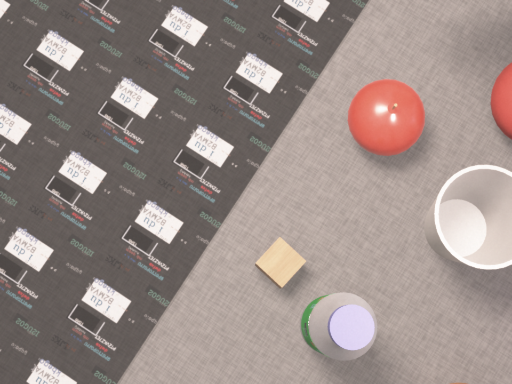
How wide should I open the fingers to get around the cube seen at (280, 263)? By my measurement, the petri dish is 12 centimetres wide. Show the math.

Distance from the camera ~ 62.4 cm
Opposite edges: (266, 250), (293, 274)
Size in pixels = sqrt((293 - 266)**2 + (274 - 250)**2) = 36 px
Focal length ~ 770 px
Real size = distance from the camera * size in pixels / focal length = 62.4 * 36 / 770 = 2.9 cm
